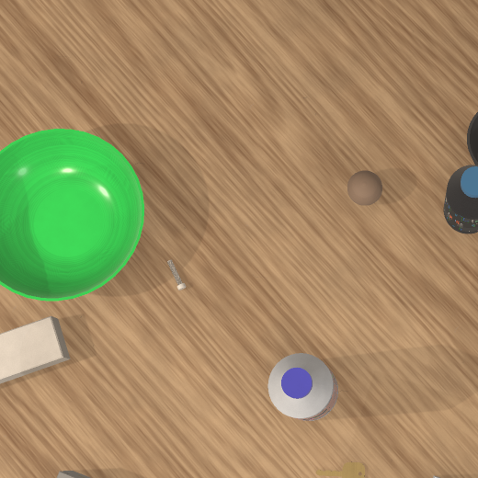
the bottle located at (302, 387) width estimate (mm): 74
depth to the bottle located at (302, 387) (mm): 1198
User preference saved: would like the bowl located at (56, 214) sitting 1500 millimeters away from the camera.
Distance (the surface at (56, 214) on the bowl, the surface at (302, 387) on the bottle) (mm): 388
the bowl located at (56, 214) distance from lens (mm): 1382
